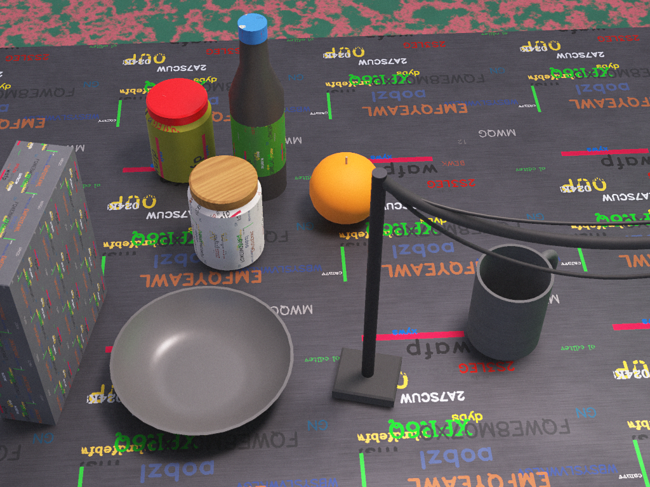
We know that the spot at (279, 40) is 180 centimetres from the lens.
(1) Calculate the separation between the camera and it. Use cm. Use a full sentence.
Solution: The spot at (279, 40) is at a depth of 180 centimetres.
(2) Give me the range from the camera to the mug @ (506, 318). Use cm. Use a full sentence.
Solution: The range from the camera to the mug @ (506, 318) is 130 centimetres.
